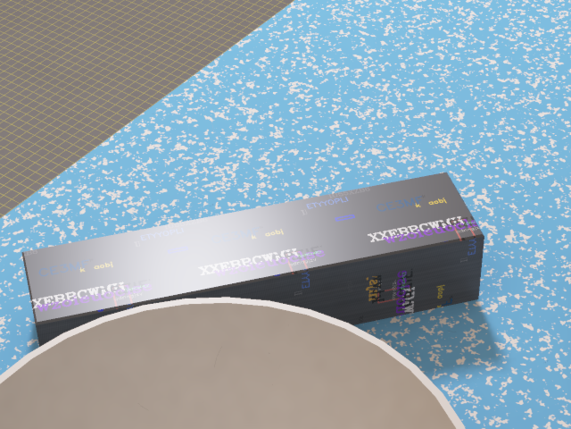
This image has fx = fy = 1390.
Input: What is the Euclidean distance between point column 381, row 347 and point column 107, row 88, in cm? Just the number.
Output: 138
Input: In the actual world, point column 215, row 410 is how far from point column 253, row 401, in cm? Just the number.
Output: 1.5
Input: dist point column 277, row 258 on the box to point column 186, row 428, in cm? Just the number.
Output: 8
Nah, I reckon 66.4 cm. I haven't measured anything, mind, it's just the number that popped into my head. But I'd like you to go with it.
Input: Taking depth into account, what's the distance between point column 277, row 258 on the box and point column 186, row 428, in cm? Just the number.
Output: 8
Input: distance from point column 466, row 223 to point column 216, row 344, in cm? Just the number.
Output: 12.1
